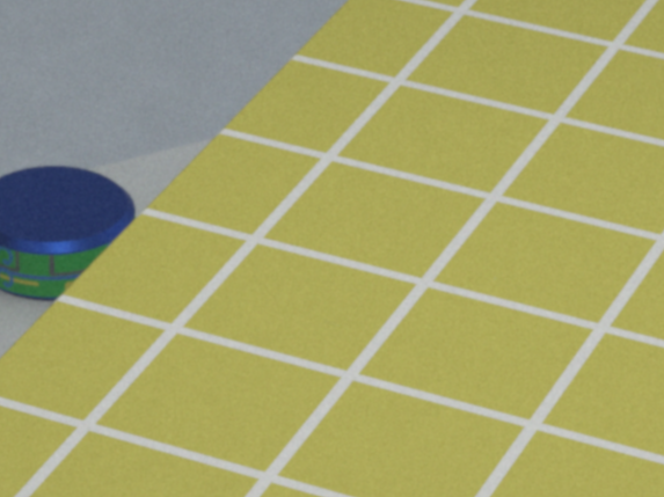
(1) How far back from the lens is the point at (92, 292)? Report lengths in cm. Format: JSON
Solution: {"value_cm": 103.2}
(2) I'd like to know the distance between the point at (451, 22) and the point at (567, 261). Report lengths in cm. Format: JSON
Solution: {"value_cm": 16.2}
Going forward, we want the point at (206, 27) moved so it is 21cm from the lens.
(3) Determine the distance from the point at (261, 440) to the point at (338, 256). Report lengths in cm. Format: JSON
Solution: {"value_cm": 10.5}
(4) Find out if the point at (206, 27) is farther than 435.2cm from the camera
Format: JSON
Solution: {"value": false}
